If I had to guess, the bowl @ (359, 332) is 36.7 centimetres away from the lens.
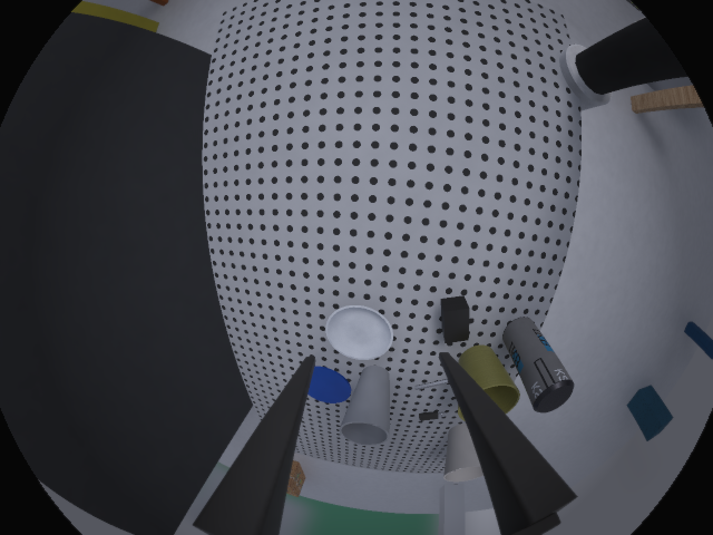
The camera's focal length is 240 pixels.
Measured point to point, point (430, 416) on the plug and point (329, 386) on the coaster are 19.5 centimetres apart.
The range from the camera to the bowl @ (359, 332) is 32.5 centimetres.
